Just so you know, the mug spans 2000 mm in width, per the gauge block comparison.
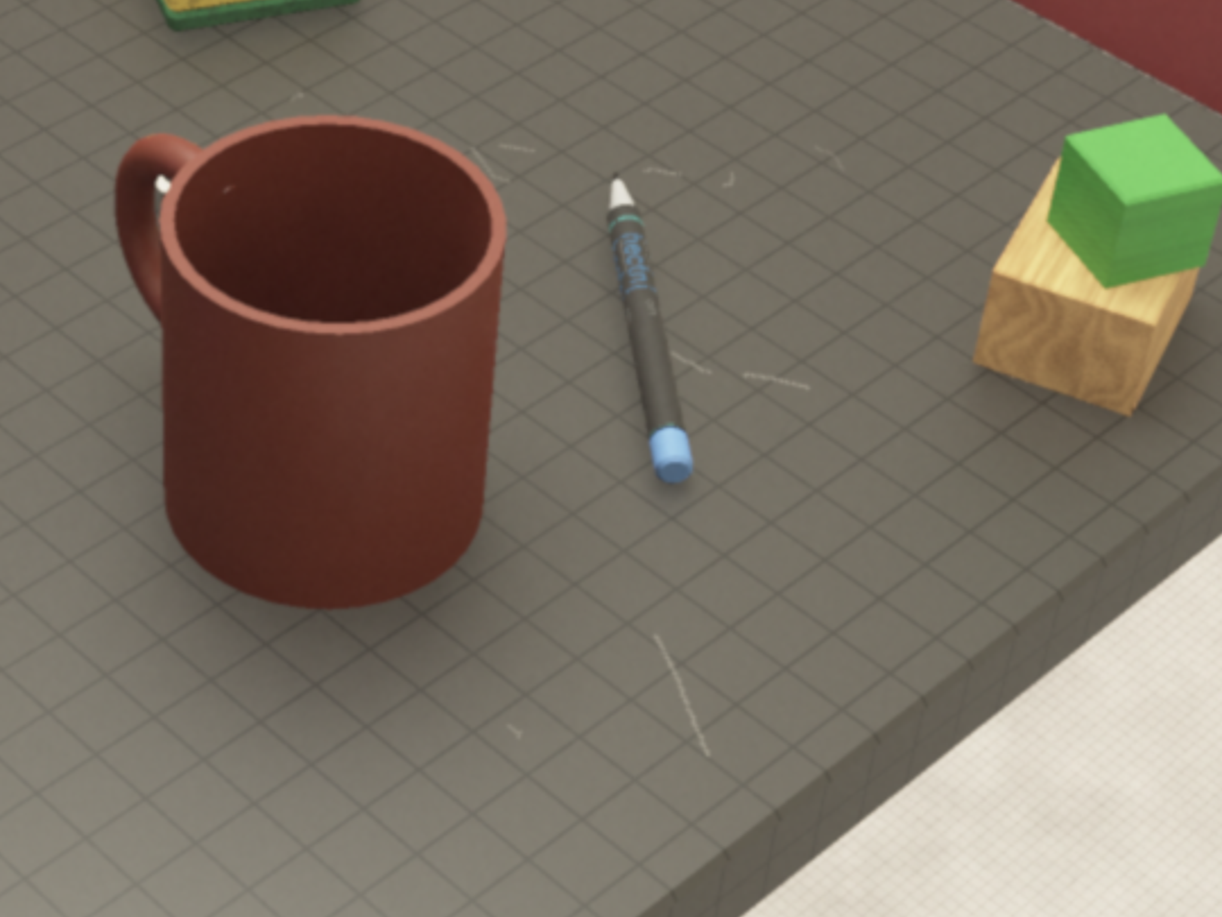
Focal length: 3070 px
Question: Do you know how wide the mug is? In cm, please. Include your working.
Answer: 2000 mm can't be right, so I'll go by the picture.
Distance ≈ 67.8 cm
Edge pixels: (164, 382), (496, 342)
Apparent size = √((496 − 164)² + (382 − 342)²) = 334 px
Actual size = distance × apparent size ÷ focal length = 67.8 × 334 ÷ 3070 = 7.4 cm
